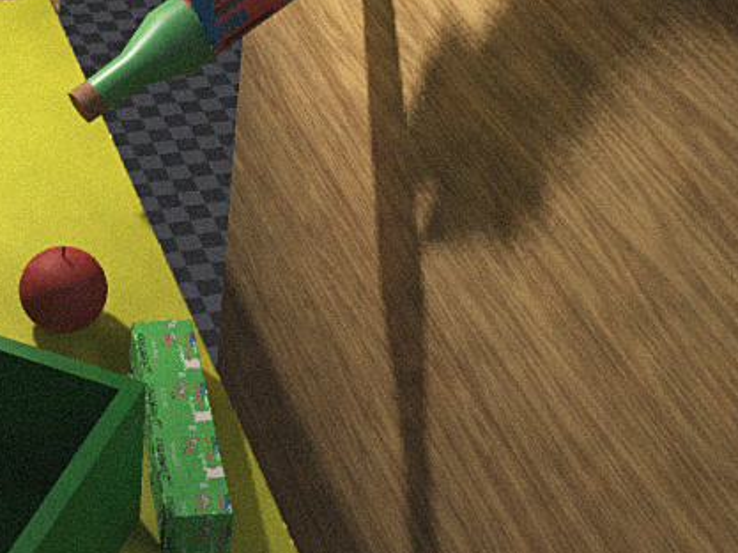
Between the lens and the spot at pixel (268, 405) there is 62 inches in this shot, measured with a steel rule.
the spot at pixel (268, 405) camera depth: 62 inches.
